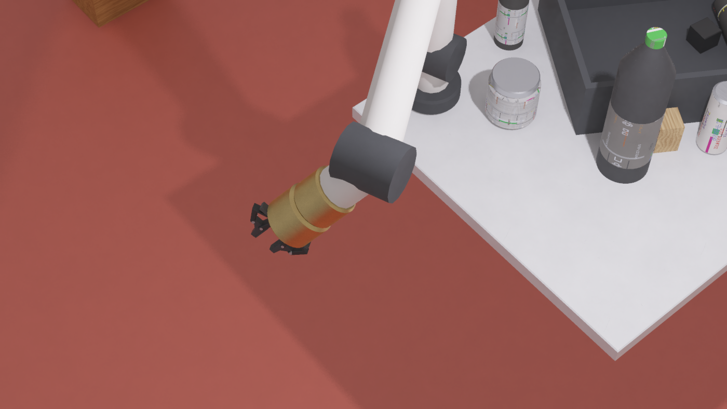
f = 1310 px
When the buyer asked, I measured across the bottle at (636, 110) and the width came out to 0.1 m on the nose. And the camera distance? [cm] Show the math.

Physical size = 10.0 cm (given)
Edge pixels: (611, 97), (665, 112)
Apparent size = sqrt((665 - 611)^2 + (112 - 97)^2) = 56 px
Distance from the camera = focal length * physical size / apparent size = 1310 * 10.0 / 56 = 233.9 cm
